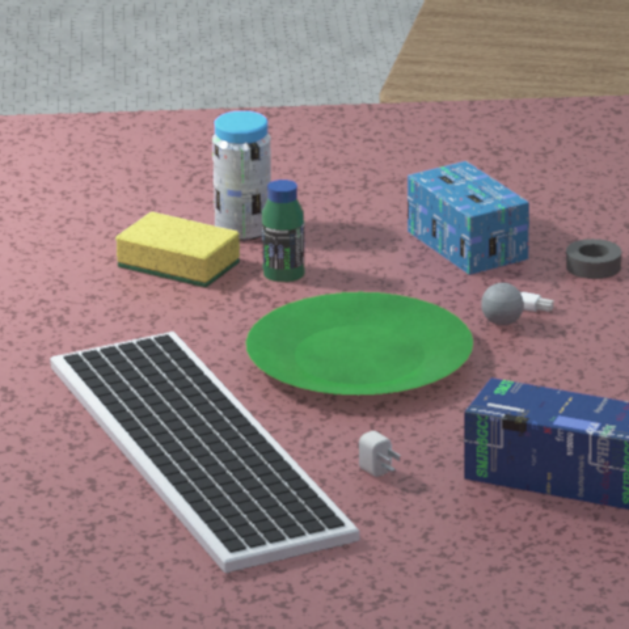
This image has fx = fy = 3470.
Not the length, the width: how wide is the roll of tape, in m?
0.06
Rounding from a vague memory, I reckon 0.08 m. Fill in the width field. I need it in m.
0.06
